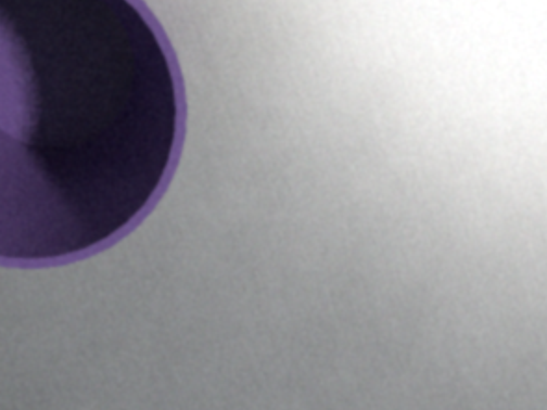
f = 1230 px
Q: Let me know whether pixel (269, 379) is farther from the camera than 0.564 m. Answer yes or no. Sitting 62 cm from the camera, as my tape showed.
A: yes
